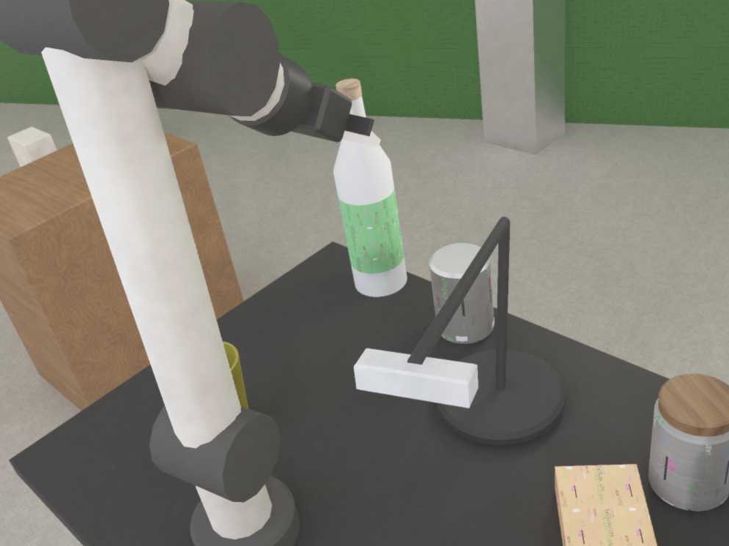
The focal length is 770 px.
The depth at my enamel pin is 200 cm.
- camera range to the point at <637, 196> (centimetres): 269
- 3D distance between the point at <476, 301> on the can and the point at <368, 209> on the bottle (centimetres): 19
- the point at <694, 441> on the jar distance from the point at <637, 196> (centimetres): 216
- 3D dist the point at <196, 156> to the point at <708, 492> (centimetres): 166
